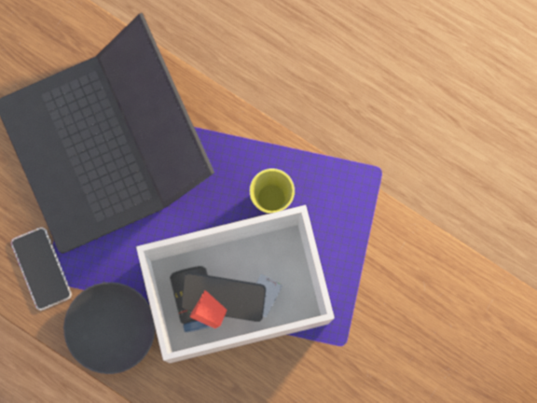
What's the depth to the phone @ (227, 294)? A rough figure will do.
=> 2.9 m
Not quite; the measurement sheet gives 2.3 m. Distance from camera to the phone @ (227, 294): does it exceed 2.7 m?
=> no
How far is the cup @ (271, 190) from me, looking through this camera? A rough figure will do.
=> 2.4 m
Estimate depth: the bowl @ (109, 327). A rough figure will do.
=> 2.4 m
